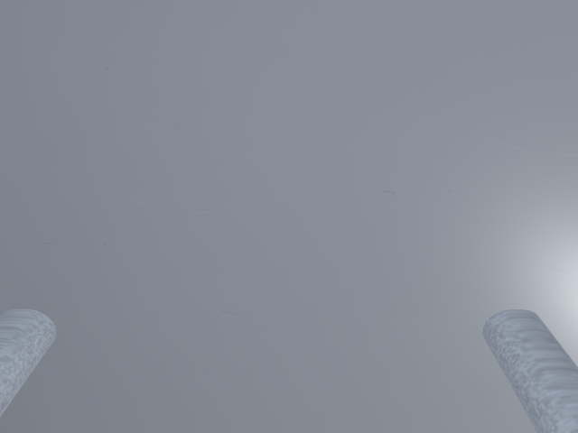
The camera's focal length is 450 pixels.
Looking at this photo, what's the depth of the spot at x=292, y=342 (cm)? 17.1
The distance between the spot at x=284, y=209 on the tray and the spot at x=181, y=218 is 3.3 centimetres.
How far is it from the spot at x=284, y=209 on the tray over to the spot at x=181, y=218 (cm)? 3.3
